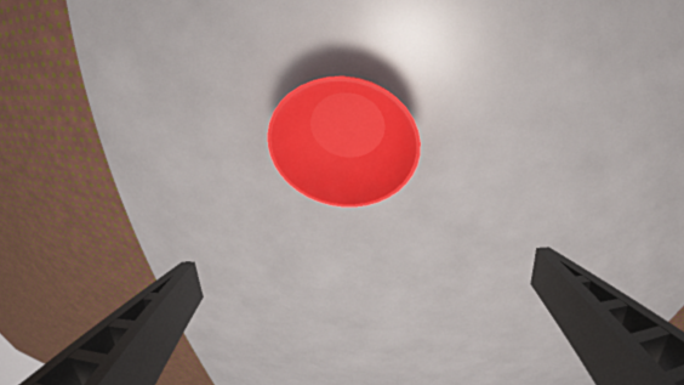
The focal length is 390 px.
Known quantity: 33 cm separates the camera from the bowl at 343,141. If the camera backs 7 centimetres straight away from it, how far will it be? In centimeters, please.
40 centimetres
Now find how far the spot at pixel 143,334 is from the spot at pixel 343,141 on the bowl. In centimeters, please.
27.2 centimetres
